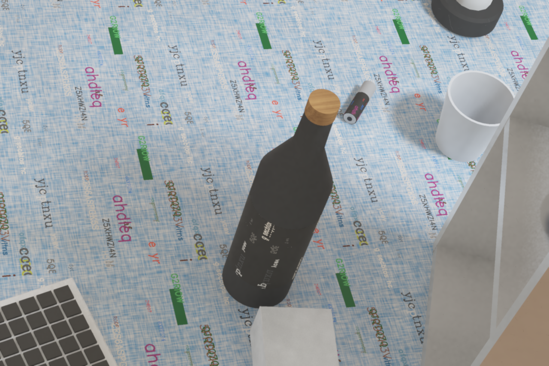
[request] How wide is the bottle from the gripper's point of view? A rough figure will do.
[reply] 7 cm
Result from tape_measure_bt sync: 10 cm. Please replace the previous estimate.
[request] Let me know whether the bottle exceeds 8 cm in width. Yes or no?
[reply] yes
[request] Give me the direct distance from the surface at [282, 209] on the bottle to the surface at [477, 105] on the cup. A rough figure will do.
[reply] 59 cm
